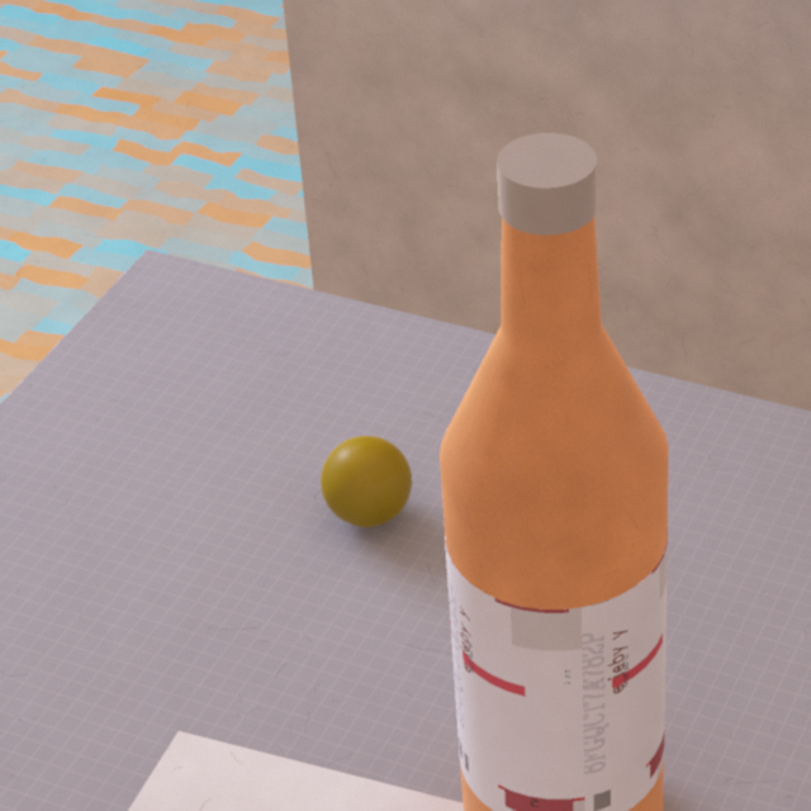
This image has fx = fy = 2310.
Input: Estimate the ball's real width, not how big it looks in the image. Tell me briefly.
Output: Around 0.039 m, I'd say.
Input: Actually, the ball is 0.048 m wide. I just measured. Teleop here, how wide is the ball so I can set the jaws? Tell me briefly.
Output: 0.048 m, as you mentioned.
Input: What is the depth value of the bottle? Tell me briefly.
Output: 0.916 m from the camera.
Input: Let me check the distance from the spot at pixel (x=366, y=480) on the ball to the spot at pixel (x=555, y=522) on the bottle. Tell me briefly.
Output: I get 0.331 m.
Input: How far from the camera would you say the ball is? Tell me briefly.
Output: The camera is 1.229 m from the ball.
